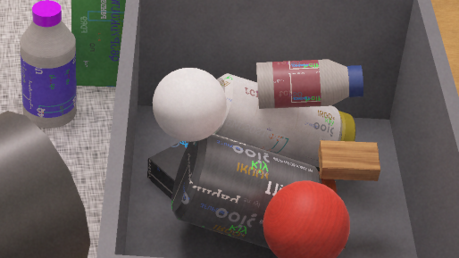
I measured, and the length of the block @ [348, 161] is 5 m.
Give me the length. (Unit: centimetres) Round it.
That 5 m doesn't fit this picture. I'd estimate 5 cm.

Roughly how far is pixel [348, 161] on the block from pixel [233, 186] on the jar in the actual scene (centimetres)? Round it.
roughly 11 cm

